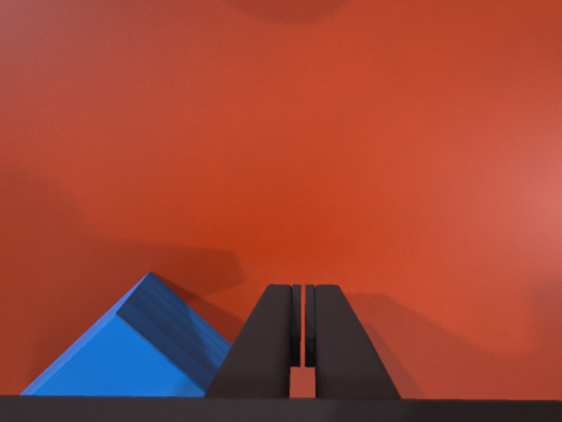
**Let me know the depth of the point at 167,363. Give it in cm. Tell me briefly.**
The depth is 8.8cm.

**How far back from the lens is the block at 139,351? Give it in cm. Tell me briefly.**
About 8.7cm from the camera.

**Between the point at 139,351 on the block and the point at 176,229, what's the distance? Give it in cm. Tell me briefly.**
Straight line: 3.5cm.

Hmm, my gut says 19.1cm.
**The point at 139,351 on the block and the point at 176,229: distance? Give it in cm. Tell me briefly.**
I'd say 3.5cm.

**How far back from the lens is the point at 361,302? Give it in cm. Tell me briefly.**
I'd estimate 11.8cm.

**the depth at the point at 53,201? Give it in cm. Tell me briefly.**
Looks like 10.8cm.

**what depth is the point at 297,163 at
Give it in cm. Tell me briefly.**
11cm or so.

